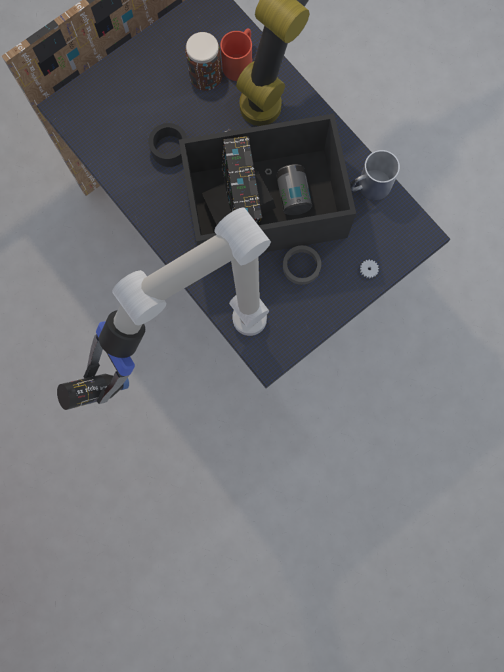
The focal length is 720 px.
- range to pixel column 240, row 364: 2.4 meters
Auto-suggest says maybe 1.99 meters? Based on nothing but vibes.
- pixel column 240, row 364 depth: 2.4 meters
